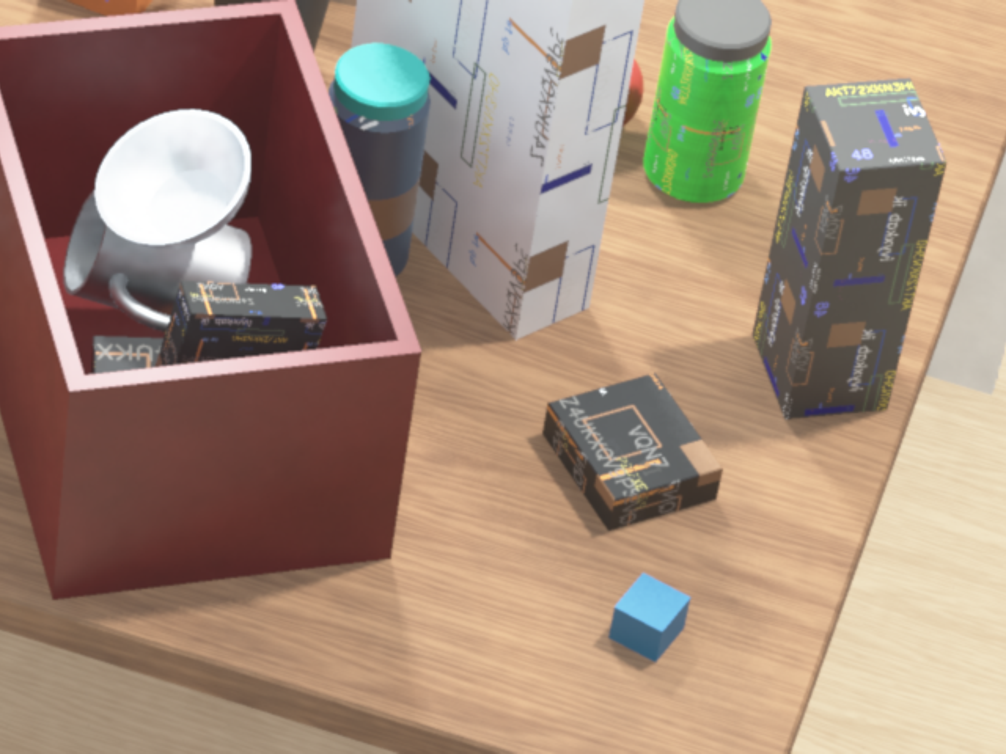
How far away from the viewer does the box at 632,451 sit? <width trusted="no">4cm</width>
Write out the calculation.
Actual size ≈ 7.9 cm
Opposite edges: (579, 485), (685, 415)
Size in the image = √((685 − 579)² + (485 − 415)²) = 127 px
Focal length ≈ 5110 px
Depth = focal length × actual size ÷ size in the image = 5110 × 7.9 ÷ 127 = 317.9 cm
